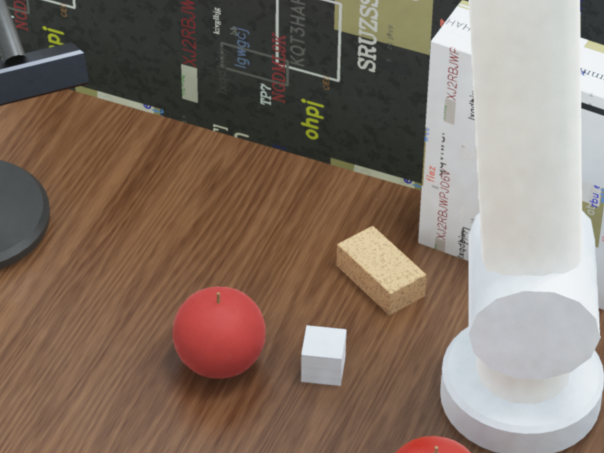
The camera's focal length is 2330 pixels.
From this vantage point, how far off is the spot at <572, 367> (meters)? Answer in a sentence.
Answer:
The scene depth at the spot at <572, 367> is 1.72 m.
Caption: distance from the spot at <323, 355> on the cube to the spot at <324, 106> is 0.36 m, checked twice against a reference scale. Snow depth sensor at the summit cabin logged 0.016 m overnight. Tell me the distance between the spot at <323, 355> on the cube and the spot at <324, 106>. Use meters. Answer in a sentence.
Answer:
The spot at <323, 355> on the cube and the spot at <324, 106> are 0.36 m apart.
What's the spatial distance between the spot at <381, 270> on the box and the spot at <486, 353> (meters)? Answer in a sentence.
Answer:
The vector from the spot at <381, 270> on the box to the spot at <486, 353> has a length of 0.19 m.
